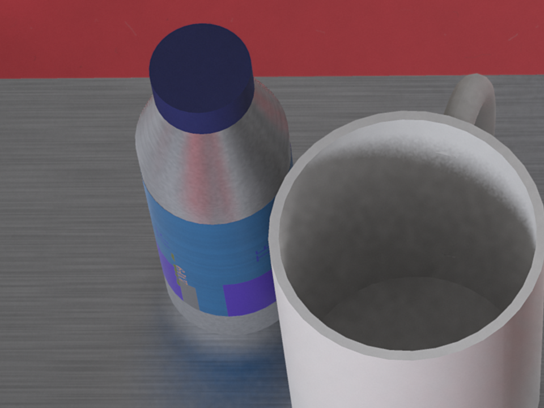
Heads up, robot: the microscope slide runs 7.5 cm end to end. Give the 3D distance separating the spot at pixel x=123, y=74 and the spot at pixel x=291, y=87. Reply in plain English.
Straight-line distance, the spot at pixel x=123, y=74 to the spot at pixel x=291, y=87: 27.1 cm.
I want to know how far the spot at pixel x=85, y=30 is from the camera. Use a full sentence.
Relative to the camera, the spot at pixel x=85, y=30 sits at a depth of 128.4 cm.
